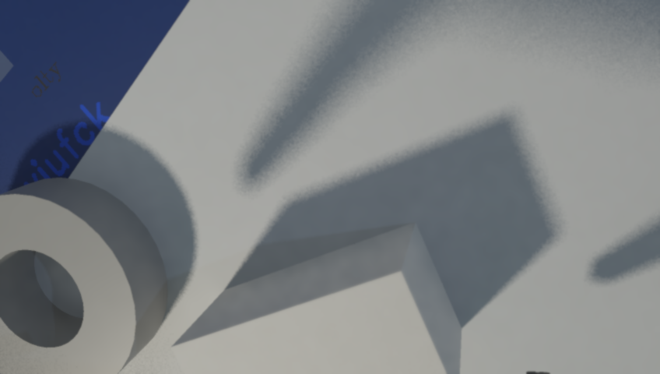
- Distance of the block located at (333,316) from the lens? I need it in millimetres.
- Approx. 138 mm
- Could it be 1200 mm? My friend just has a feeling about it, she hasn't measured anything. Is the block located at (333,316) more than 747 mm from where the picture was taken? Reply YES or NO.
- NO
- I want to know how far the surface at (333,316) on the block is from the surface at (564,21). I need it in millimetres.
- Approx. 89 mm
